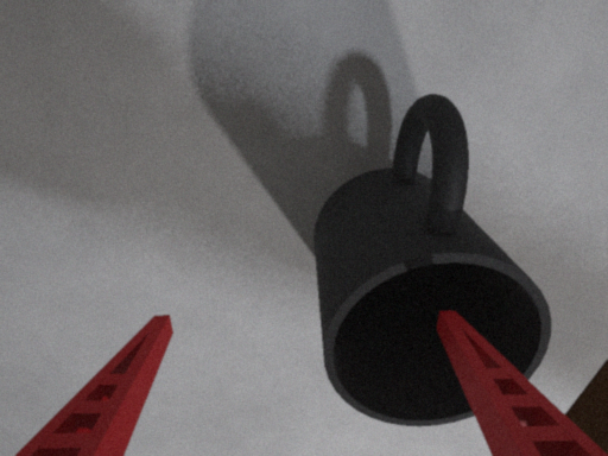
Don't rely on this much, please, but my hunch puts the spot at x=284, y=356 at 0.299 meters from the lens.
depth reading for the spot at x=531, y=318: 0.122 meters.
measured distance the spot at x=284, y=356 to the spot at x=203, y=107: 0.142 meters.
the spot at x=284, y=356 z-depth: 0.222 meters.
